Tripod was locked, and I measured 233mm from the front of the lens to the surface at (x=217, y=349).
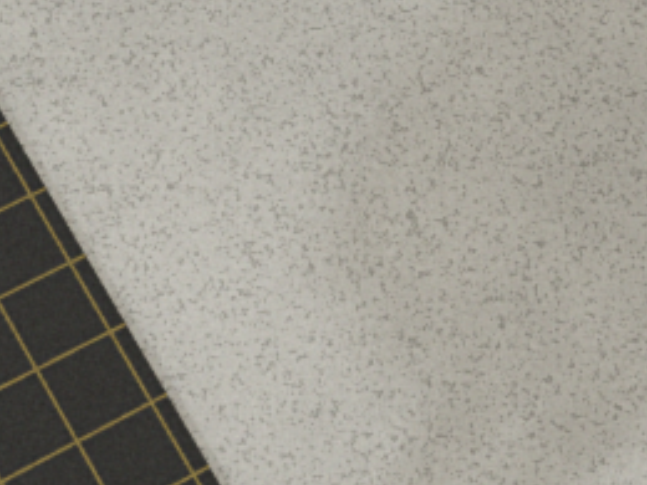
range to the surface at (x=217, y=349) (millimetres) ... 233
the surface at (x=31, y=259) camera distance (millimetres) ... 230
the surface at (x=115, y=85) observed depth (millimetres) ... 247
